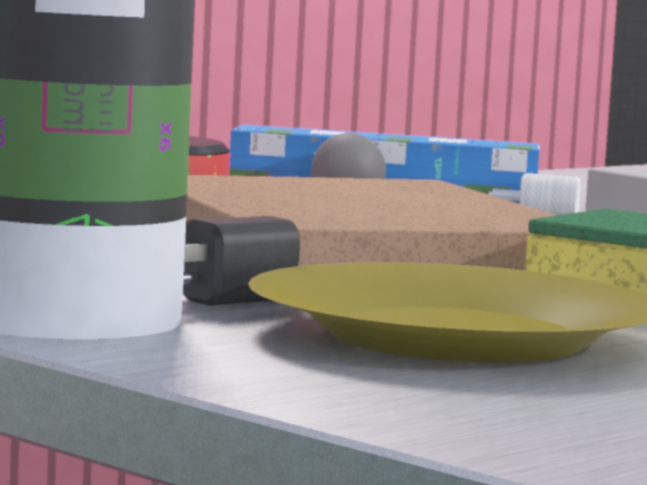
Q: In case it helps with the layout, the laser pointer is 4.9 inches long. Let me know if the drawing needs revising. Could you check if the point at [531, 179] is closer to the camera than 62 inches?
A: Yes
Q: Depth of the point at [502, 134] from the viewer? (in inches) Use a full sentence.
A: The z-distance from the camera to the point at [502, 134] is 78.8 inches.
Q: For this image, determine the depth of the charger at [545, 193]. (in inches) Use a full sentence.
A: The camera sees the charger at [545, 193] at a depth of 45.1 inches.
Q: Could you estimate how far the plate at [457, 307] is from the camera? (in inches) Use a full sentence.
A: The scene depth at the plate at [457, 307] is 31.8 inches.
